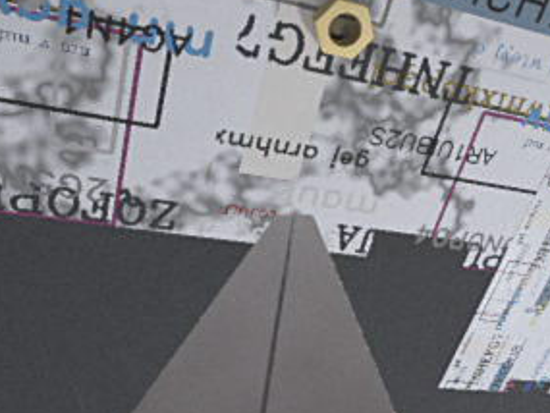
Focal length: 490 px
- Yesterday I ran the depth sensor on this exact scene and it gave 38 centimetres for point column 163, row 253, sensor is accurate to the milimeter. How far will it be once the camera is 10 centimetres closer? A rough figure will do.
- 28 centimetres
